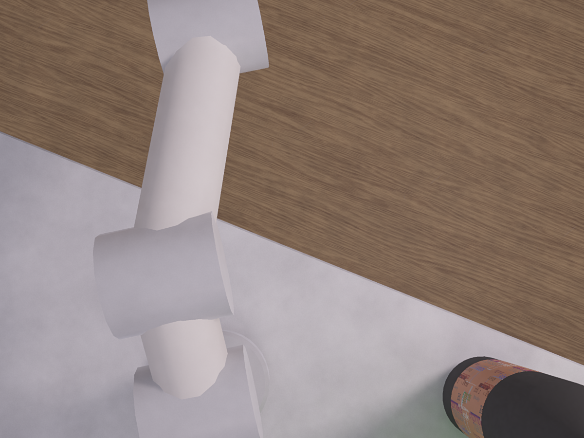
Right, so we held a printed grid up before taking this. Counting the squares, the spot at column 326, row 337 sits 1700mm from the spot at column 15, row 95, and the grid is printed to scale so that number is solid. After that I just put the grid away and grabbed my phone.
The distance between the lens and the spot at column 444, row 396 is 1065mm.
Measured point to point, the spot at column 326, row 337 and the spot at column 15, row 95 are 1700mm apart.
